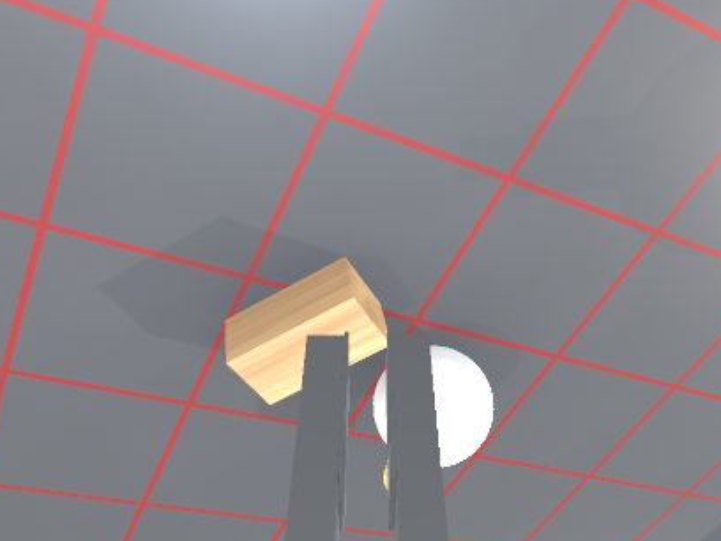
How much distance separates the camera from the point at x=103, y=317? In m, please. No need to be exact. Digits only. 0.21
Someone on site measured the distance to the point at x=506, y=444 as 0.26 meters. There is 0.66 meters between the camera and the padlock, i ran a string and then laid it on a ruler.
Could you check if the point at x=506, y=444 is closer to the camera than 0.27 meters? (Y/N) Y.
